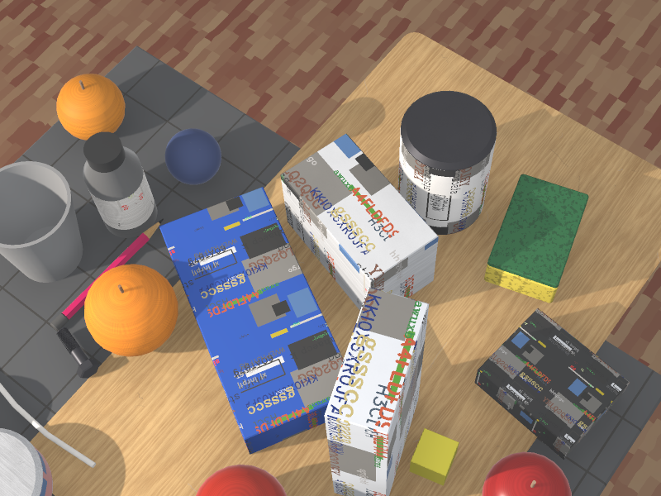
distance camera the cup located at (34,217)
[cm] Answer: 87.1
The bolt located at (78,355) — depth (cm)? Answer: 81.7
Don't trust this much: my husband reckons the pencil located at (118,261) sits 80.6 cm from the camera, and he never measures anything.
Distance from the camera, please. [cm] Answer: 86.1
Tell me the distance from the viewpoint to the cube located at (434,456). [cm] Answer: 75.3
